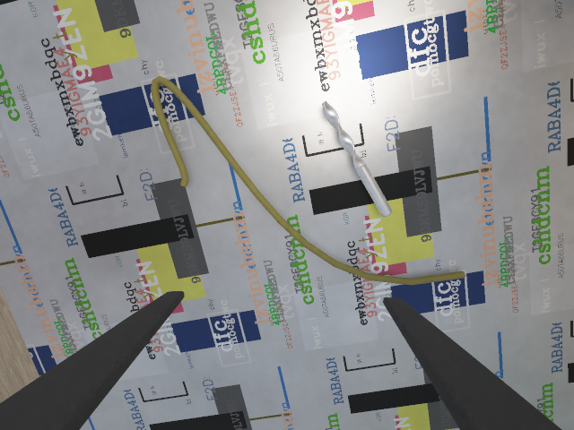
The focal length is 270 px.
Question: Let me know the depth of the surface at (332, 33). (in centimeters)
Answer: 23.8 centimeters

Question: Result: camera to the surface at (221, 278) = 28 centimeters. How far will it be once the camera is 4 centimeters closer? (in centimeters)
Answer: 24 centimeters

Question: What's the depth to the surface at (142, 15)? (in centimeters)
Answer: 23.4 centimeters

